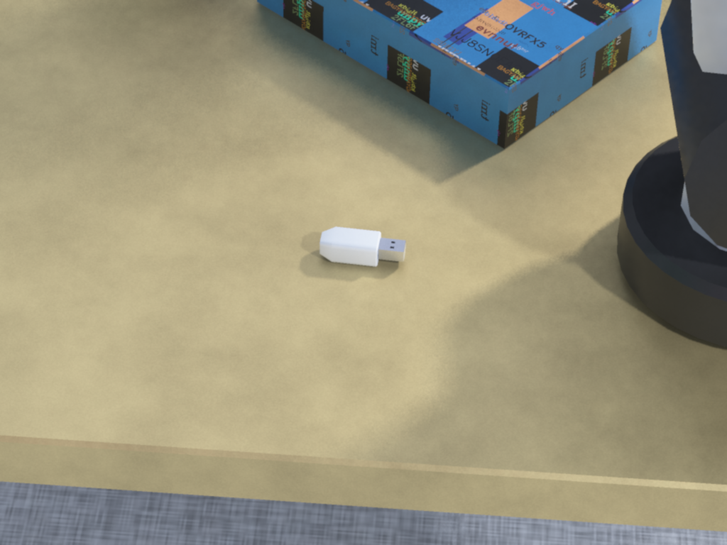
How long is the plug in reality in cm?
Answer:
3.9 cm
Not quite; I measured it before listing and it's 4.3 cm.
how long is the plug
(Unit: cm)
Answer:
4.3 cm
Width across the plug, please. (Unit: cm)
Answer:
1.7 cm
